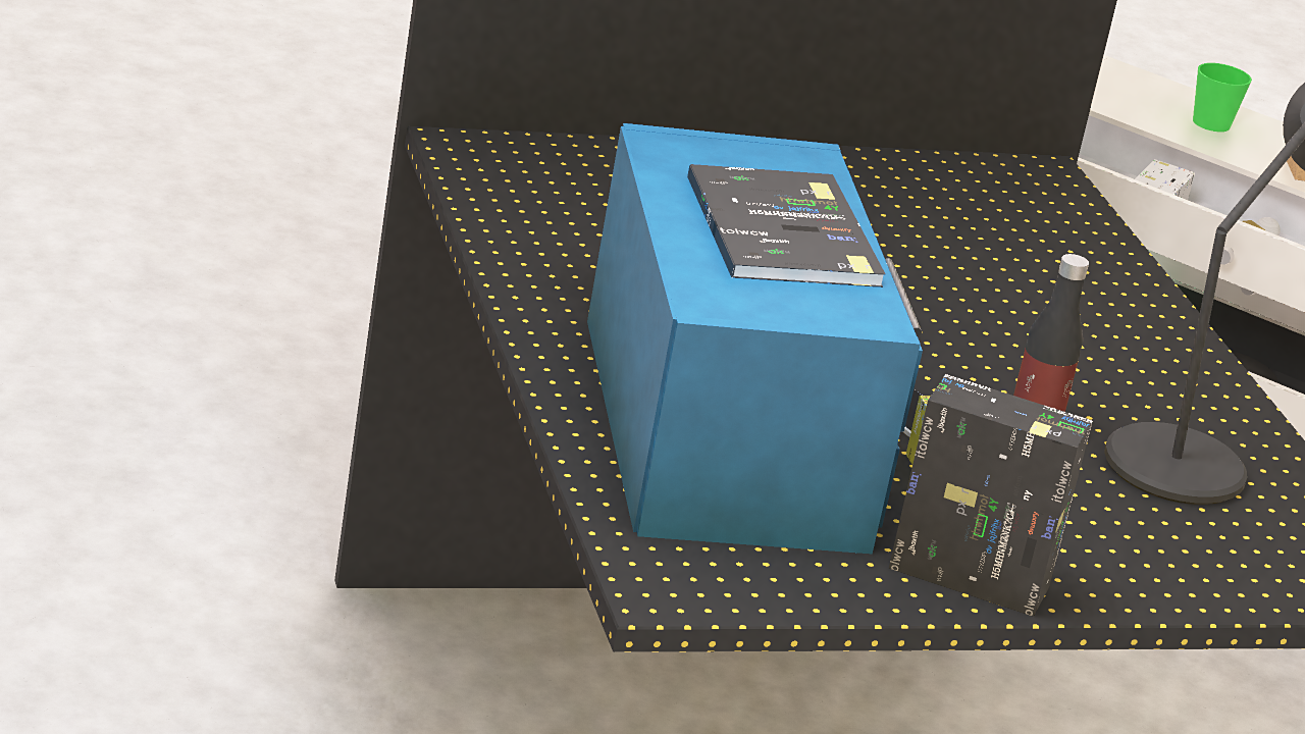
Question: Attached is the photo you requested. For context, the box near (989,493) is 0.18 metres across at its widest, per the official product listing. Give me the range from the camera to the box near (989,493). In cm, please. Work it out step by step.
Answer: Actual span ≈ 18.0 cm (as stated)
Edges: (910, 474), (1067, 515)
Span in the image = √((1067 - 910)² + (515 - 474)²) = 162 px
Focal length ≈ 3110 px
Distance = focal length × actual span / span in the image = 3110 × 18.0 / 162 = 345.6 cm
